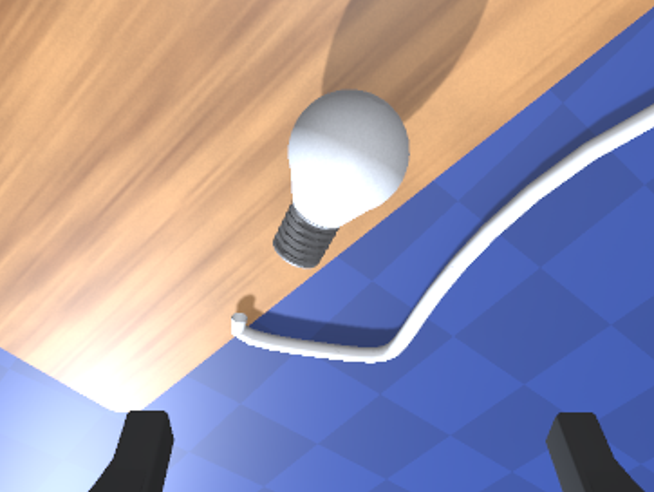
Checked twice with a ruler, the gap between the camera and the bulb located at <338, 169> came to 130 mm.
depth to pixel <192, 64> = 146 mm
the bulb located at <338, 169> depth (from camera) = 130 mm
